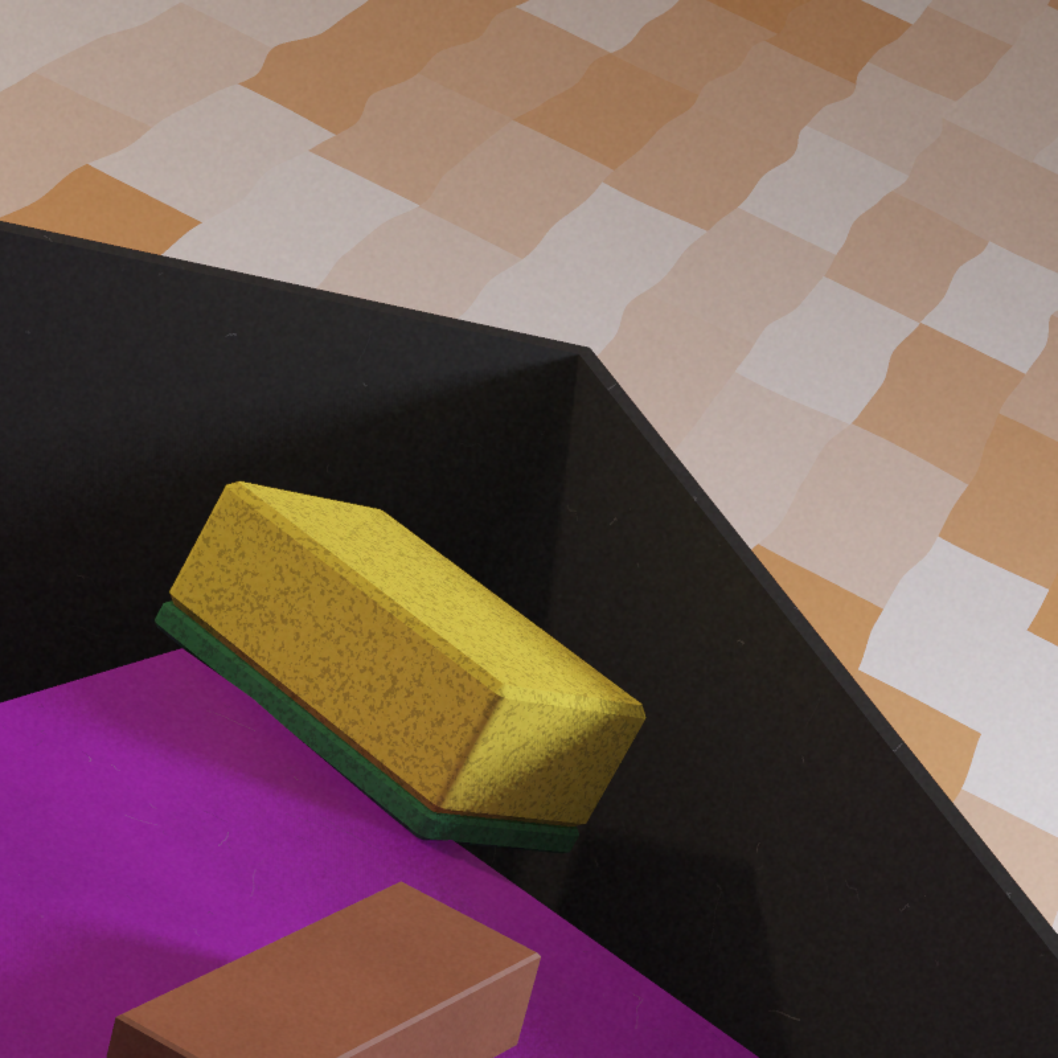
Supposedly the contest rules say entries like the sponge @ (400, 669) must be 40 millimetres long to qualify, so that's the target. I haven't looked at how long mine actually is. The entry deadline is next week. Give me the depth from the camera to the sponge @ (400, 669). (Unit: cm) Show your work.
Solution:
True size ≈ 10.0 cm
Edge pixels: (203, 527), (589, 815)
Apparent size = √((589 - 203)² + (815 - 527)²) = 482 px
Focal length ≈ 4190 px
Depth = focal length · true size / apparent size = 4190 · 10.0 / 482 = 86.9 cm
